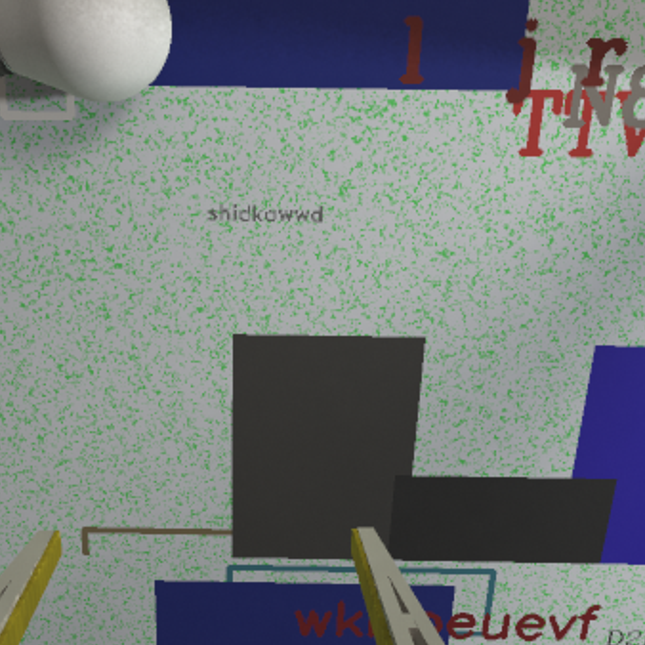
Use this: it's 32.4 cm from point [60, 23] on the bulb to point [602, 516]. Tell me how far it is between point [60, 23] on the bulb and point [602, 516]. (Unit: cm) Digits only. 32.4
